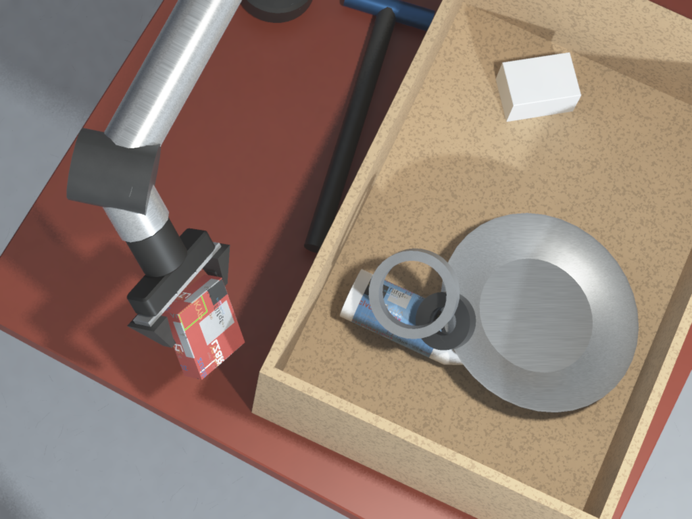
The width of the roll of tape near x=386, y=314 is 0.1 m.
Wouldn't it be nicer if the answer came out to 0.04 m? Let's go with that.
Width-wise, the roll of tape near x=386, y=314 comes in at 0.1 m.
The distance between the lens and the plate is 2.21 m.
